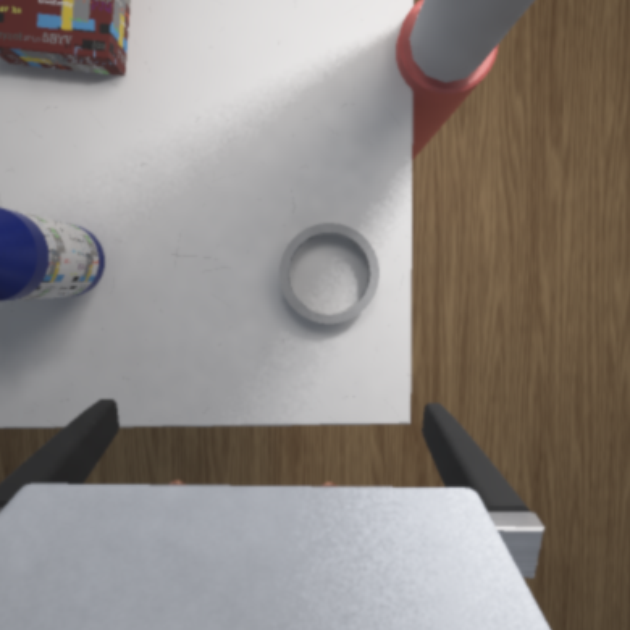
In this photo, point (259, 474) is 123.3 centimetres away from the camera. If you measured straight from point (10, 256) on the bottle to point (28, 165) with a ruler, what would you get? approximately 17.2 centimetres
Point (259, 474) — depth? 123.3 centimetres
